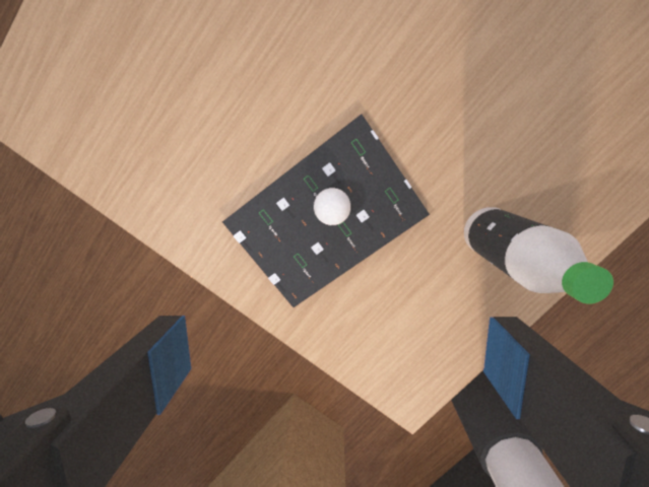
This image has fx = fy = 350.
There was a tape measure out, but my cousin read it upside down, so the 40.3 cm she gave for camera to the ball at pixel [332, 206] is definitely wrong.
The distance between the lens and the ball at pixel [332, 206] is 38.2 cm.
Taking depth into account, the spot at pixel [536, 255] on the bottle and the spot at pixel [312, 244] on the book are 24.4 cm apart.
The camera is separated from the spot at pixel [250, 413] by 156.6 cm.
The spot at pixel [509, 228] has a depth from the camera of 34.7 cm.
